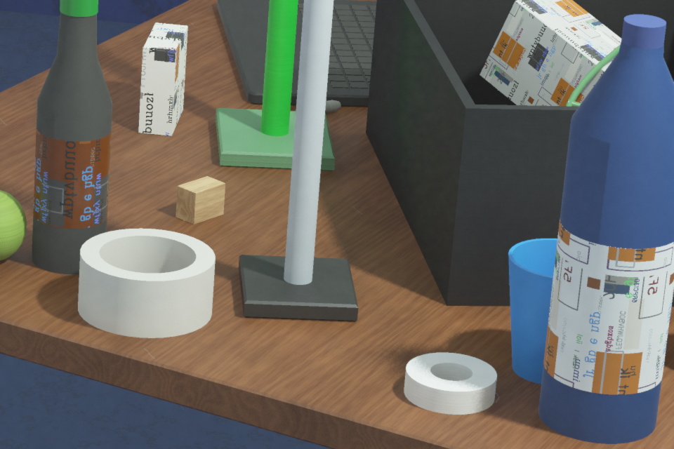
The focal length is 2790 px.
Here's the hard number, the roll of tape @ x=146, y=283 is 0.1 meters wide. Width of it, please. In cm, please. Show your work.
Actual span ≈ 10.0 cm (from the question)
There's nothing to calculate: the width is 10.0 cm.
